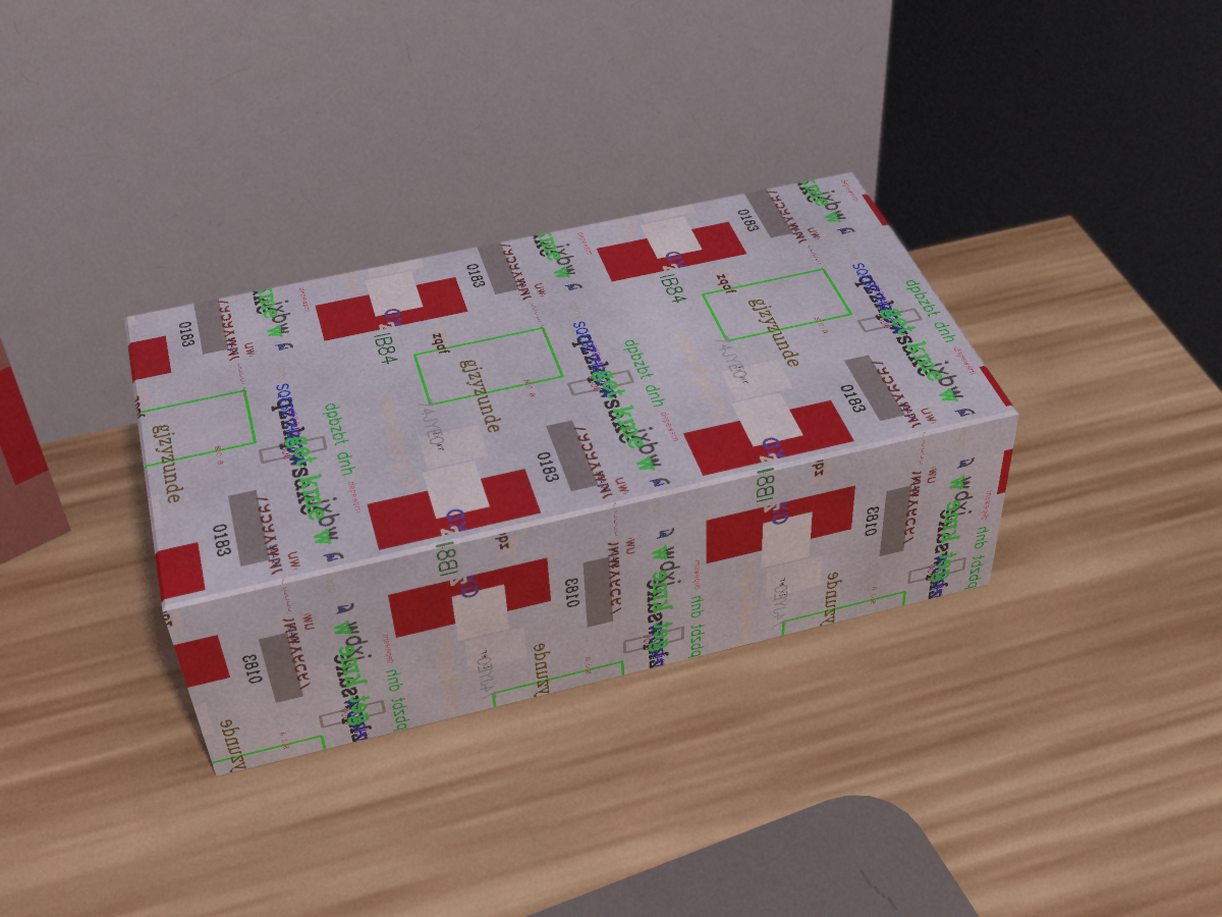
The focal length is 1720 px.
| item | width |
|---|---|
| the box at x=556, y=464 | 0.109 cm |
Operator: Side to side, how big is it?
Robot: About 0.109 m, going by the photo. Is 0.109 cm a typo?
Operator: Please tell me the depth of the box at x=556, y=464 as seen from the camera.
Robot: 0.362 m
